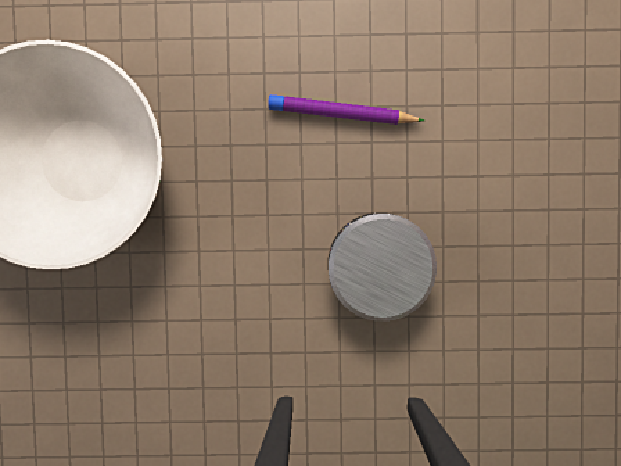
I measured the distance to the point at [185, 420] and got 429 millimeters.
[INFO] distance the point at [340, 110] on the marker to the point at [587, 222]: 205 millimeters
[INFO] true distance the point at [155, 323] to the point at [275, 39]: 233 millimeters
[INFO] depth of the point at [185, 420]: 429 millimeters
